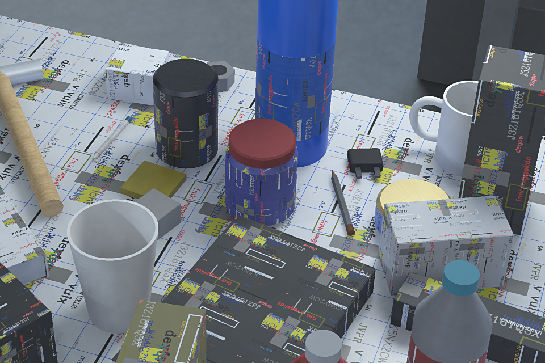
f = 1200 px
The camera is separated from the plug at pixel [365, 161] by 140.3 centimetres.
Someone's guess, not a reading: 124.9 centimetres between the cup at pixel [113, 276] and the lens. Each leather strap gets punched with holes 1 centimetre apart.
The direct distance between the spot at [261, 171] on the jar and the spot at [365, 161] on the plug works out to 17.3 centimetres.
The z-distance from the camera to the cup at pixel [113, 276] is 114 centimetres.
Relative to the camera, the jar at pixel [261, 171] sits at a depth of 127.8 centimetres.
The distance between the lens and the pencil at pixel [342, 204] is 135.4 centimetres.
